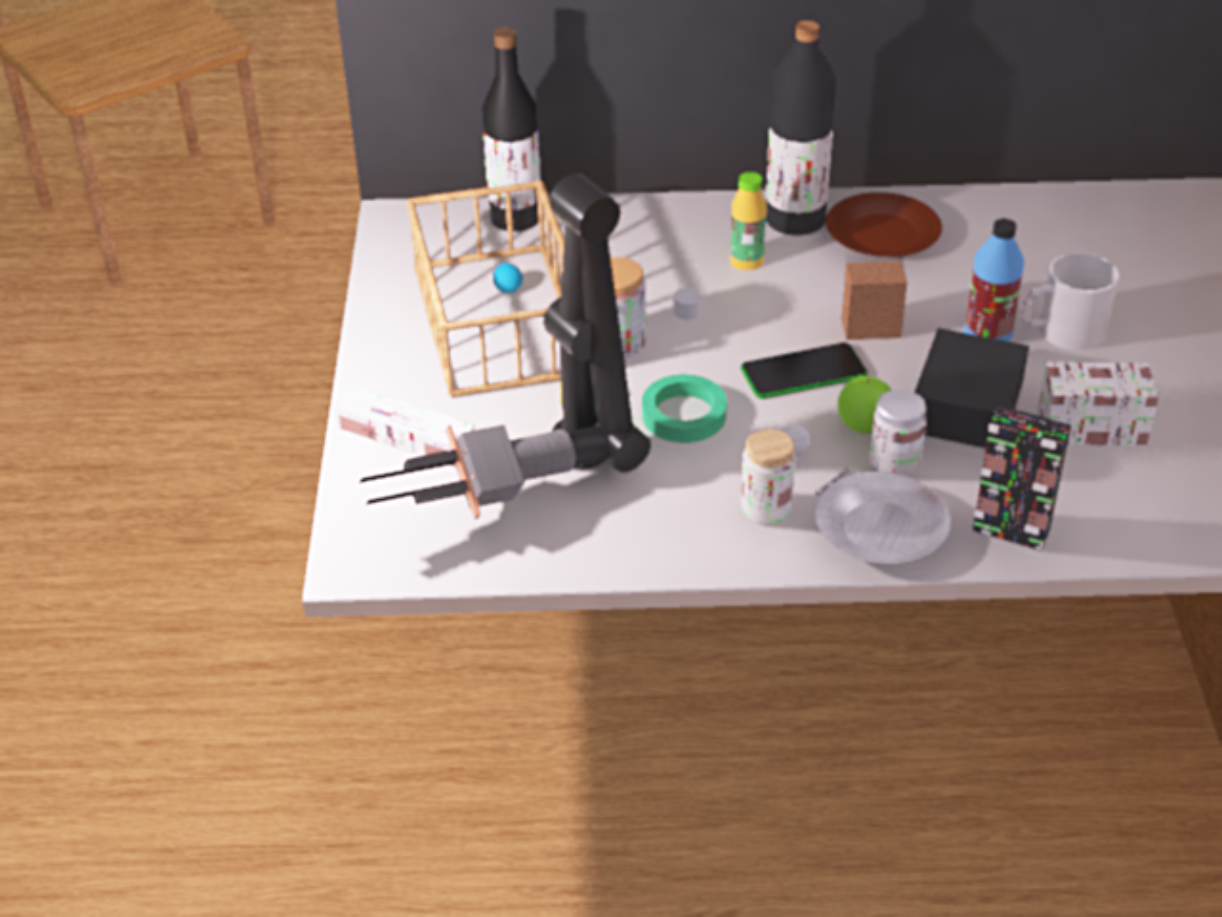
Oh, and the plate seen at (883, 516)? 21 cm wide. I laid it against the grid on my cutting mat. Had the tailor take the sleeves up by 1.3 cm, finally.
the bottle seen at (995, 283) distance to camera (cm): 309
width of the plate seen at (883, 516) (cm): 21
